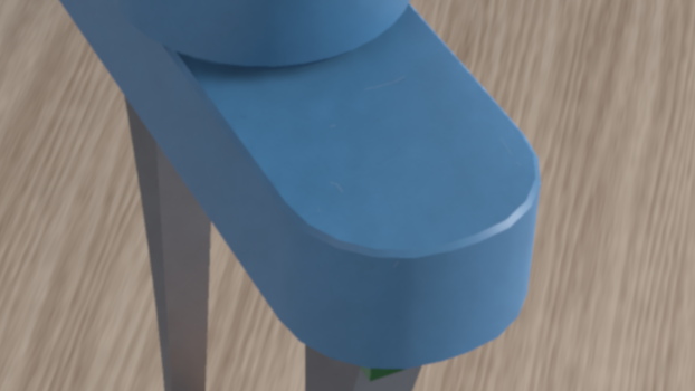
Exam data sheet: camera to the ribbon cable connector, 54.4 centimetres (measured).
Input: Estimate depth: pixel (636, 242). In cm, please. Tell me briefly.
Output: About 181.1 centimetres.
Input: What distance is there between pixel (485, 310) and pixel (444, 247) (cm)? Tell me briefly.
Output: Just about 1.8 centimetres.
